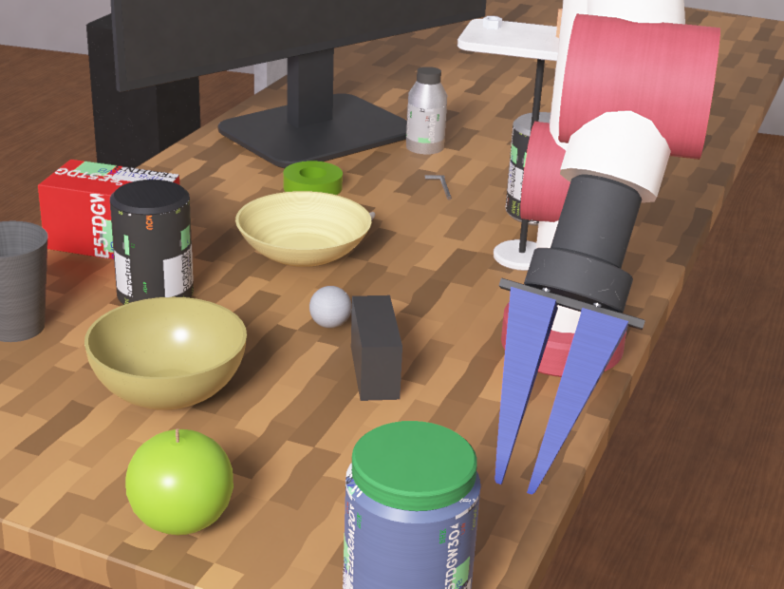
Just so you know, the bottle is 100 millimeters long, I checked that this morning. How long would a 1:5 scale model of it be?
20 millimeters.

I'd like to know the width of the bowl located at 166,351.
Around 126 millimeters.

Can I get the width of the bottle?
Around 44 millimeters.

